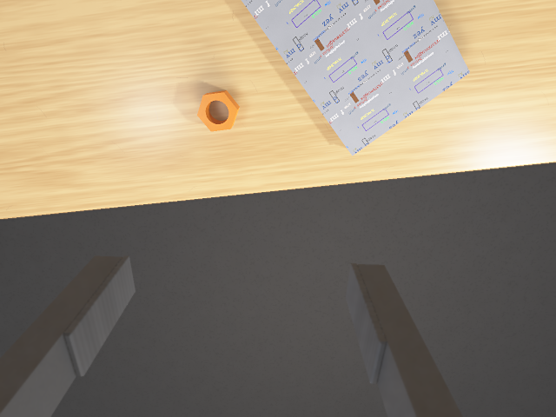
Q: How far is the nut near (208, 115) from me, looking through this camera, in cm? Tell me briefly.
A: Approximately 36 cm.
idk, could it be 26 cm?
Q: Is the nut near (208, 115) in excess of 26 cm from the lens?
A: Yes.
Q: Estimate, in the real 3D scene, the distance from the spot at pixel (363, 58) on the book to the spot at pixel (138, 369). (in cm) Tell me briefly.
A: Estimated: 175 cm.
